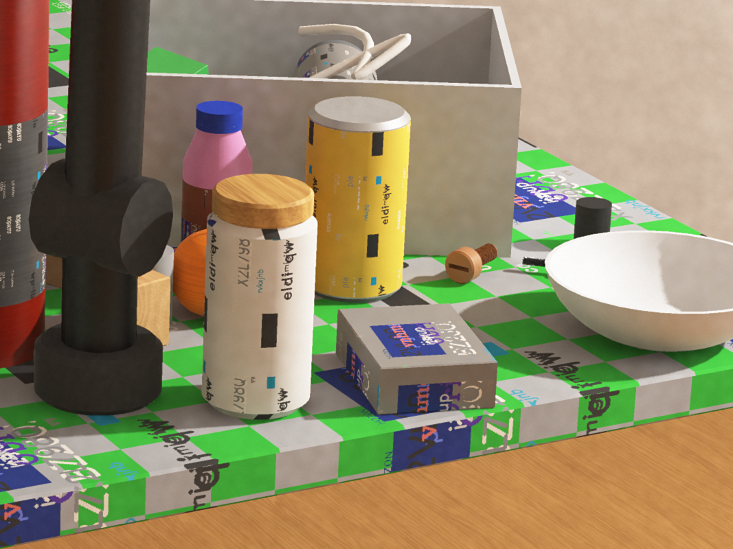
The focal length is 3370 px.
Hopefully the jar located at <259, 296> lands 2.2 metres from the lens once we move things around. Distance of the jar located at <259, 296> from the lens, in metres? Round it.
2
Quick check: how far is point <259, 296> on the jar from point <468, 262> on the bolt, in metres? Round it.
0.3
